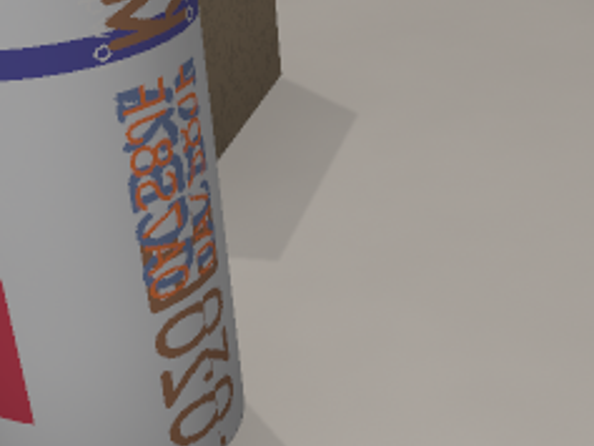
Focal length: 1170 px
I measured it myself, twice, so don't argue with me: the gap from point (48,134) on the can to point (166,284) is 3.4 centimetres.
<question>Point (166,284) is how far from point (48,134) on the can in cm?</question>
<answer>3.4</answer>
